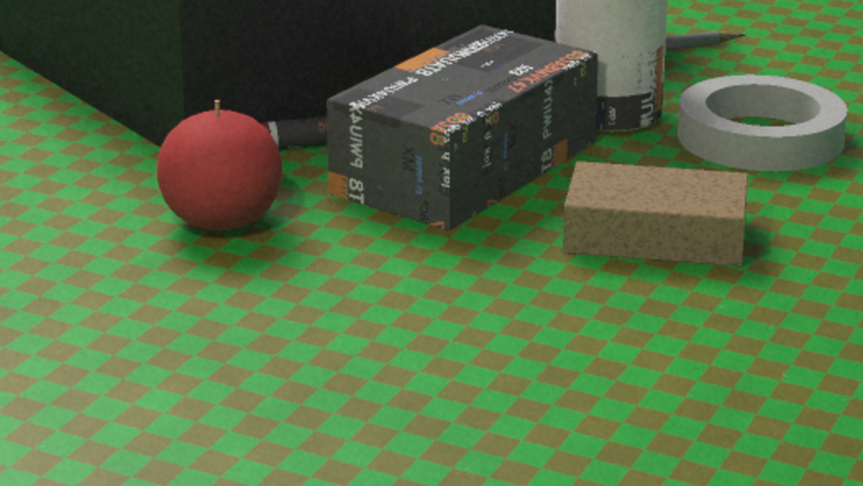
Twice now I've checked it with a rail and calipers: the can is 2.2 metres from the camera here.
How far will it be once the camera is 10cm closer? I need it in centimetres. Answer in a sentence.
It works out to 210cm.

